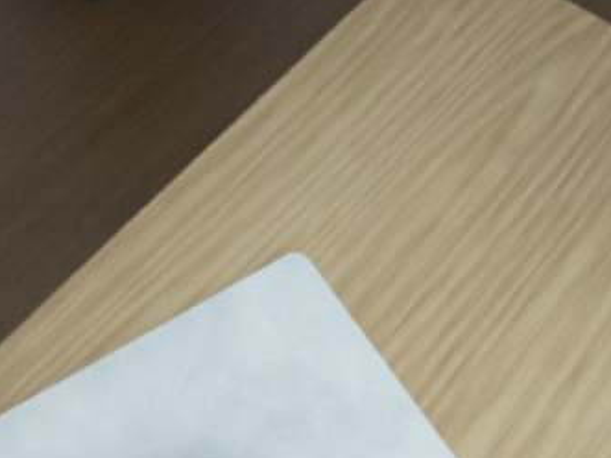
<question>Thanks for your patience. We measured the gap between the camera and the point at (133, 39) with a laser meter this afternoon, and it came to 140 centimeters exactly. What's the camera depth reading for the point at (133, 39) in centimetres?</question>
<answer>140 cm</answer>
